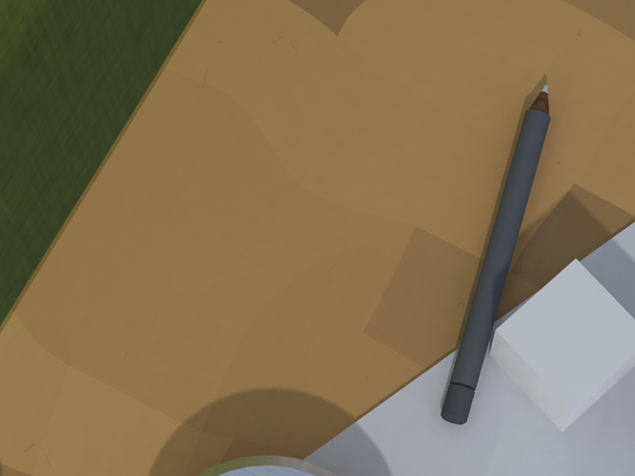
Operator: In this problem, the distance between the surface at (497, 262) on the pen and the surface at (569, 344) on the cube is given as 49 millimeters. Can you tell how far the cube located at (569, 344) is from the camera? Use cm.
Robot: 69.3 centimetres.
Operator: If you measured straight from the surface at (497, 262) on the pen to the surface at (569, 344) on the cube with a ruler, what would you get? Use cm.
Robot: 4.9 centimetres.
